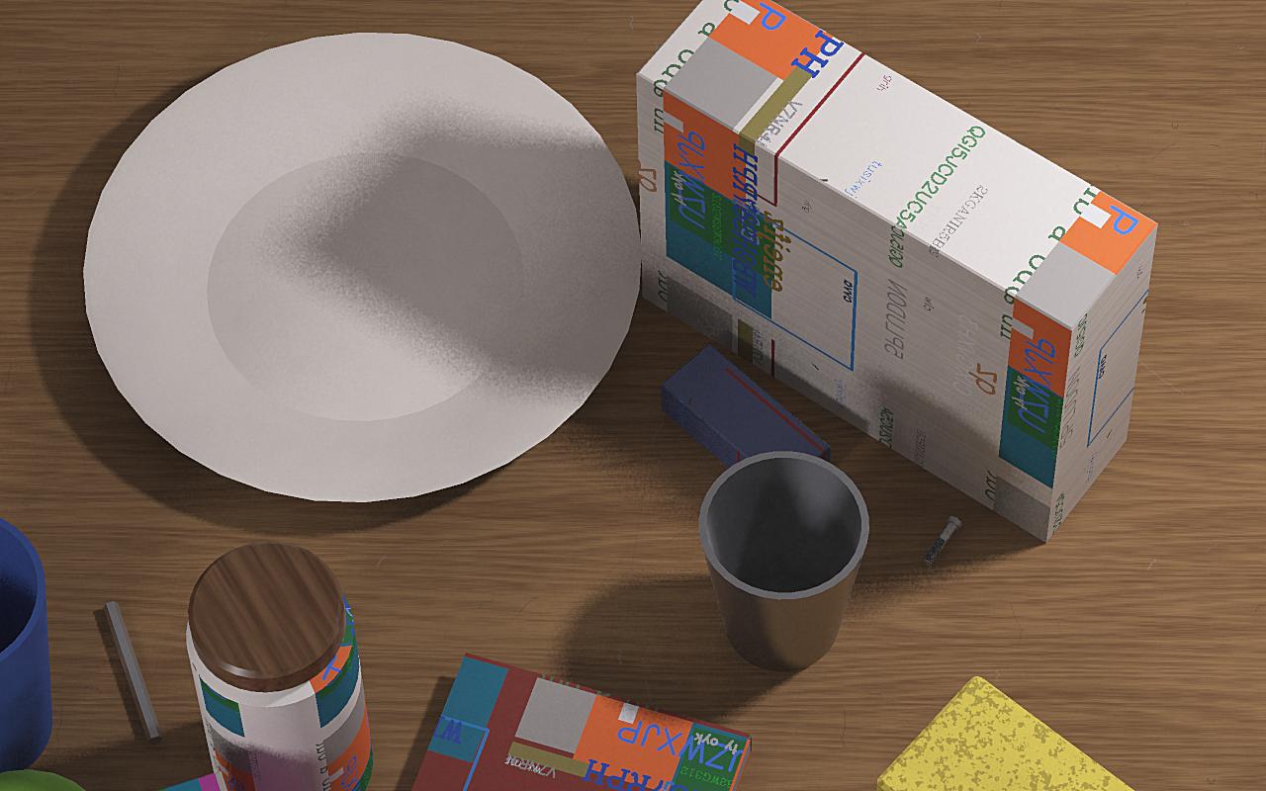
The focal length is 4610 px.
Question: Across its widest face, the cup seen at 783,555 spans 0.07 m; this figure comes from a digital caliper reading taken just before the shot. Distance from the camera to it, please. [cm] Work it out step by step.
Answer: True span ≈ 7.0 cm (given)
Endpoints: (699, 533), (853, 583)
Apparent span = √((853 - 699)² + (583 - 533)²) = 162 px
Depth = focal length · true span / apparent span = 4610 · 7.0 / 162 = 199.2 cm
